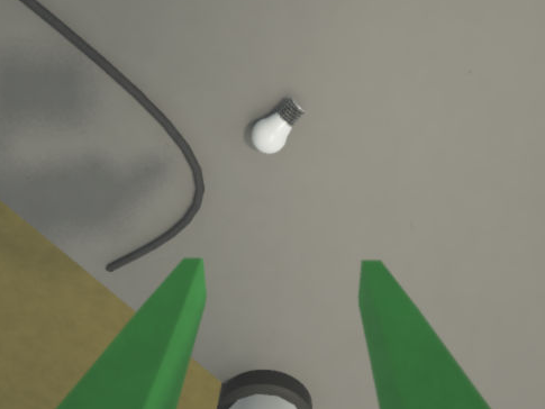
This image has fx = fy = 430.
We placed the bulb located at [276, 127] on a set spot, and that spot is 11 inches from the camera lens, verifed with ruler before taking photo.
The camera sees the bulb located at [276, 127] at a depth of 11 inches.
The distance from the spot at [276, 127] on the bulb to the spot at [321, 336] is 8 inches.
